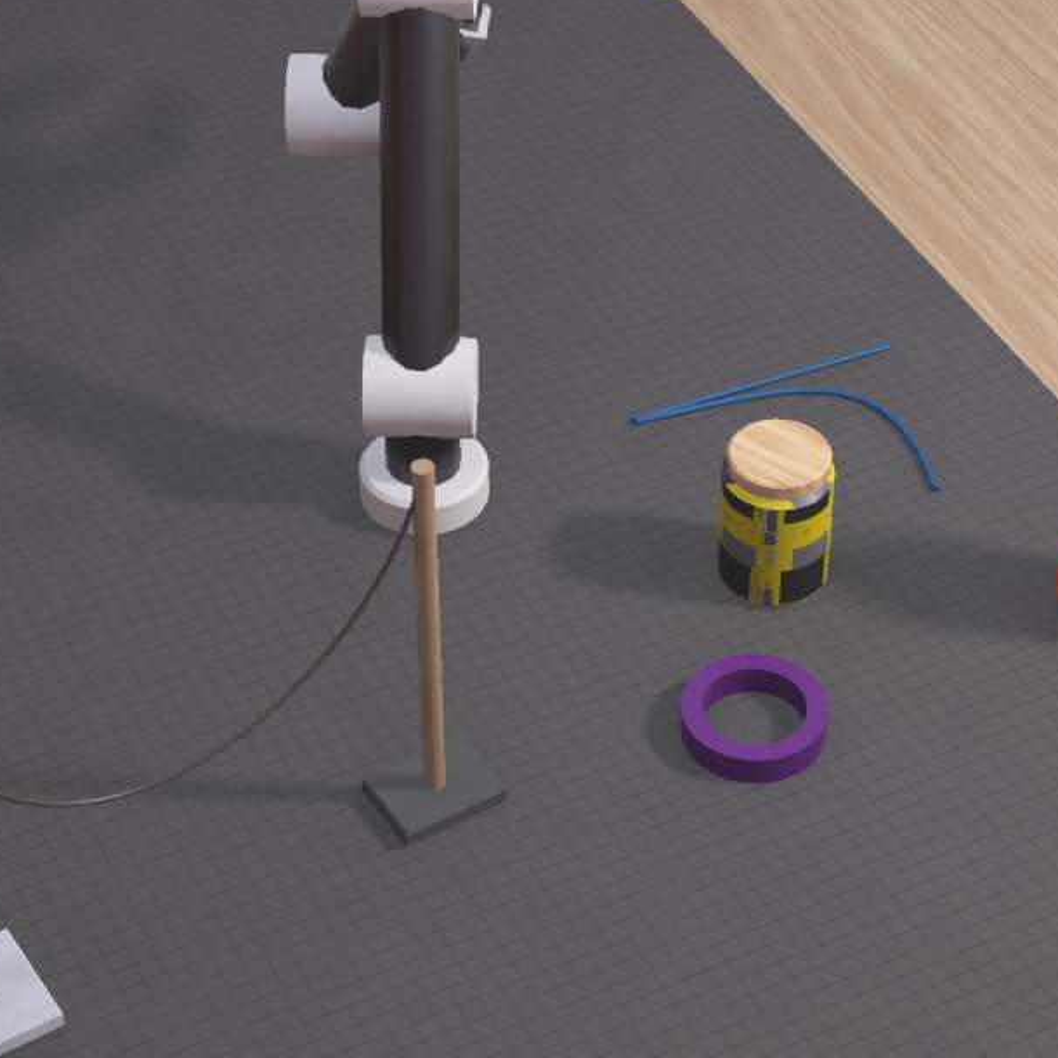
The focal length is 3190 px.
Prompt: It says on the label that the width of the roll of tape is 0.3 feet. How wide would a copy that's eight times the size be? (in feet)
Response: 2.4

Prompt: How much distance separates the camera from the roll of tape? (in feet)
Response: 6.5

